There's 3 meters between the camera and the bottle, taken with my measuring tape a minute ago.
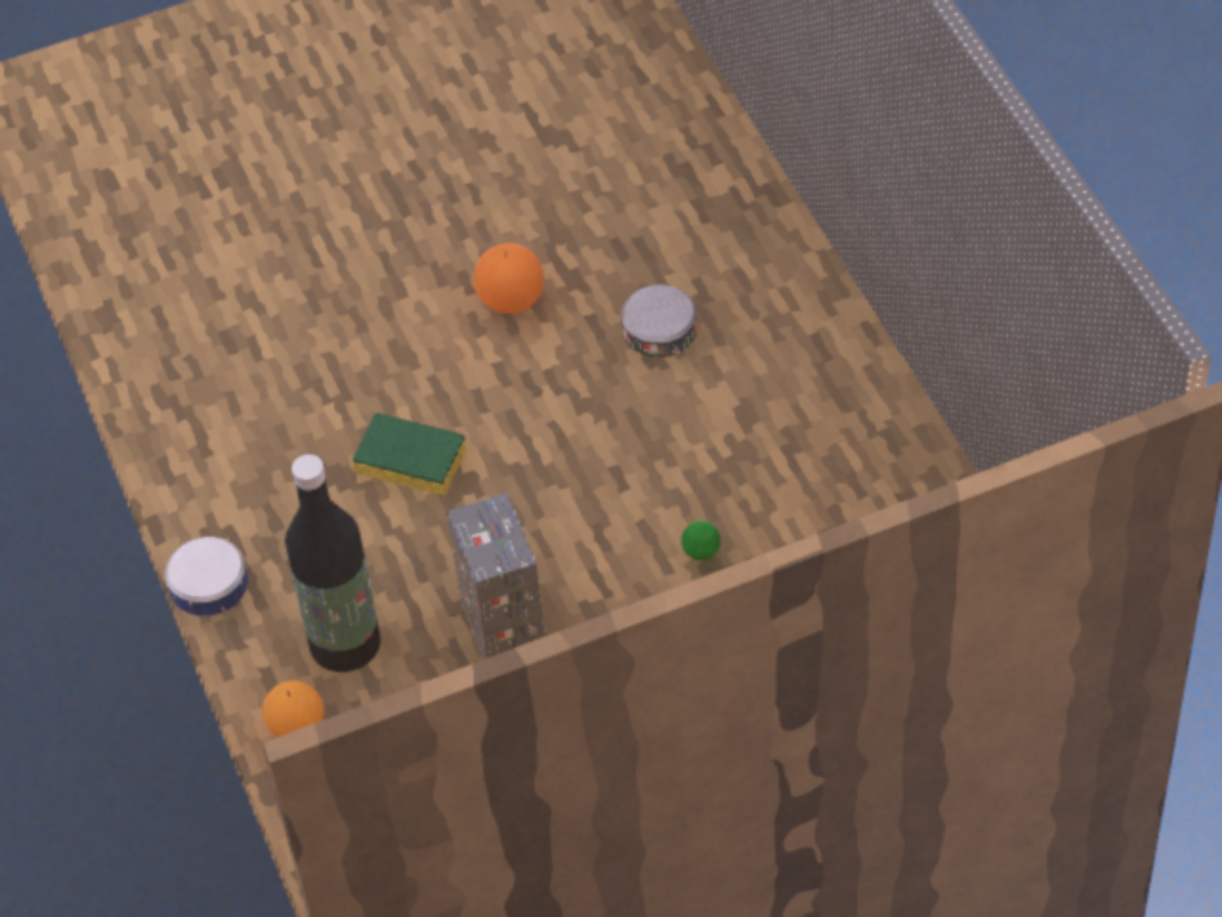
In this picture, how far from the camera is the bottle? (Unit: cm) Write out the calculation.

Distance from the camera ≈ 300.0 cm (as stated)
No estimate is needed, so the answer is 300.0 cm.
